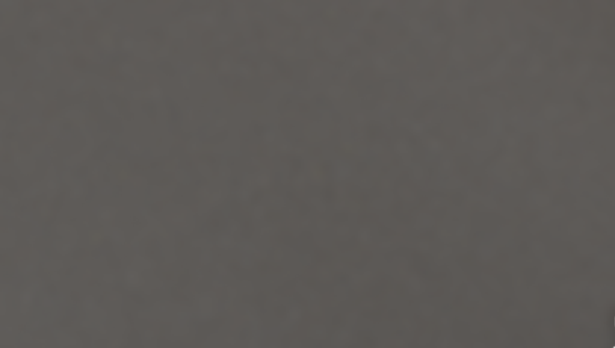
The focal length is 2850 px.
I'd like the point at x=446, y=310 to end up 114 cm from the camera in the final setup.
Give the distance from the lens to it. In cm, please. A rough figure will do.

It's roughly 103 cm from the lens.

